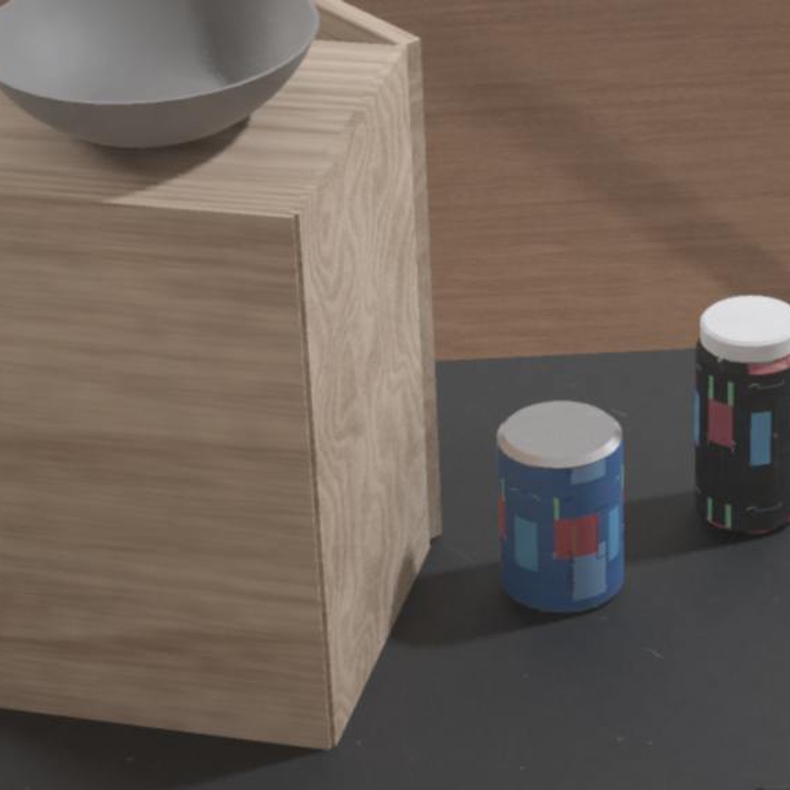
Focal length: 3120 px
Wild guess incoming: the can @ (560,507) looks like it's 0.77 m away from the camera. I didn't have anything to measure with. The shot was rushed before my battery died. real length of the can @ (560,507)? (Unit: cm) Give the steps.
Depth: about 186.2 cm
Opposite edges: (558, 402), (563, 613)
Size in the image = sqrt((563 - 558)^2 + (613 - 402)^2) = 211 px
Physical size = depth * size in the image / focal length = 186.2 * 211 / 3120 = 12.6 cm
